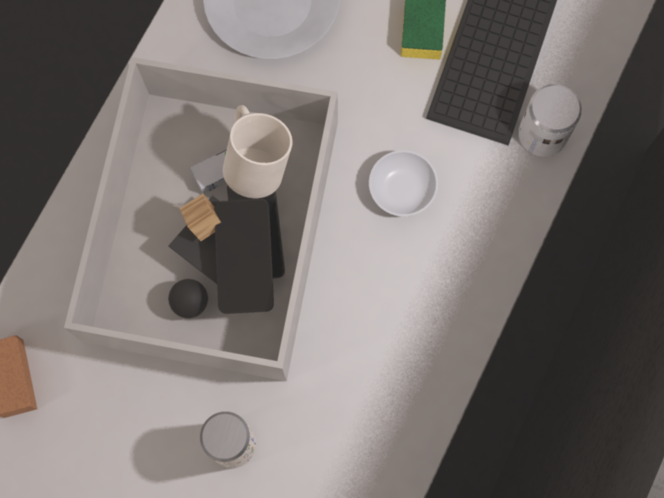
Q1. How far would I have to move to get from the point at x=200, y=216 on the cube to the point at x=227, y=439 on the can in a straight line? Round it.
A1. 0.3 meters.

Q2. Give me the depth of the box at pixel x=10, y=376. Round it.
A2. 1.6 meters.

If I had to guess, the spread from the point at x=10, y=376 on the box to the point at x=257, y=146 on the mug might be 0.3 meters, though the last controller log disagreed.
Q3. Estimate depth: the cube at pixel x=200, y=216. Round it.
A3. 1.6 meters.

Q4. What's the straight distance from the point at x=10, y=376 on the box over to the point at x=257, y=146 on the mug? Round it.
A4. 0.5 meters.

